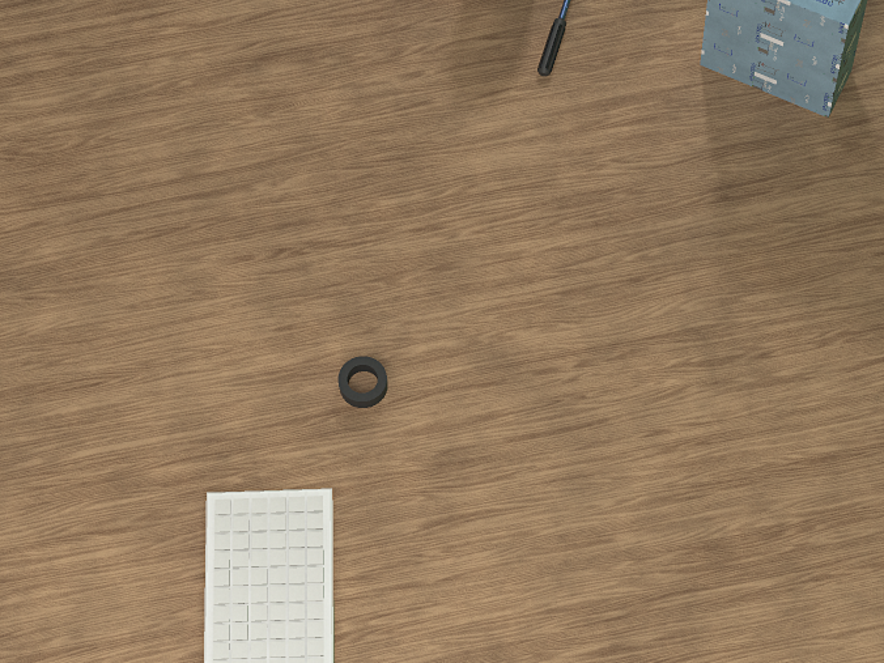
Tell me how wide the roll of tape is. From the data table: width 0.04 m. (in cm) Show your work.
True size: about 4.0 cm (from the question)
There's nothing to calculate: the width is 4.0 cm.
